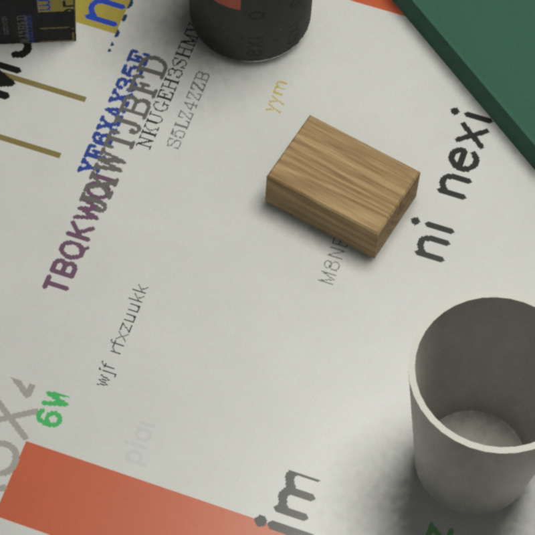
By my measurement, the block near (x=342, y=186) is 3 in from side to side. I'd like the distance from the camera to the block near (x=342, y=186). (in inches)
49 in
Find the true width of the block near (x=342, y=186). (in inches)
3 in
